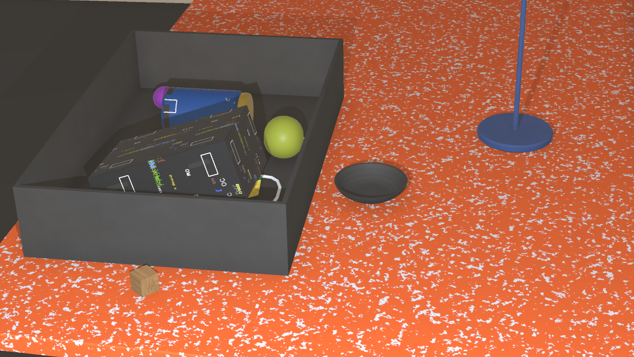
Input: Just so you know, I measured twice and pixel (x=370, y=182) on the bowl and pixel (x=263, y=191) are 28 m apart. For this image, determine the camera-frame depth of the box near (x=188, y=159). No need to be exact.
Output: about 1.7 m
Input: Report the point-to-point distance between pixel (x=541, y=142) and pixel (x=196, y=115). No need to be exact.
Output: about 0.6 m
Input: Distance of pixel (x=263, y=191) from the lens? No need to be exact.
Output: about 1.9 m
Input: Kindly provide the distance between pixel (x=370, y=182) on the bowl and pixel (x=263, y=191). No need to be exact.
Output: That 28 m doesn't fit this picture. I'd estimate 0.2 m.
